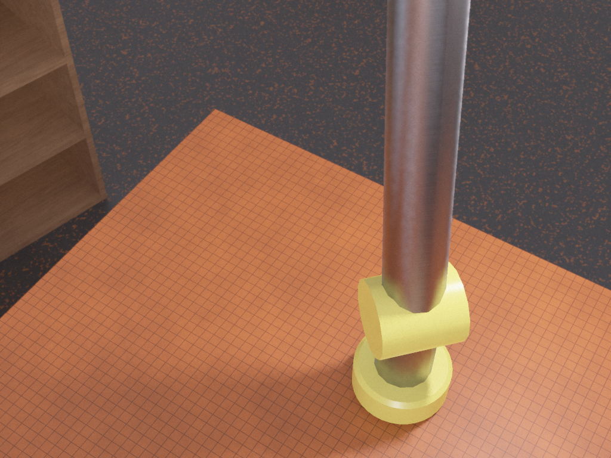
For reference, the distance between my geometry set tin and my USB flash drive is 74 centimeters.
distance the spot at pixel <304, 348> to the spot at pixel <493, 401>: 17.5 centimeters
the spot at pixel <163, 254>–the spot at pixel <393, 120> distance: 37.9 centimeters
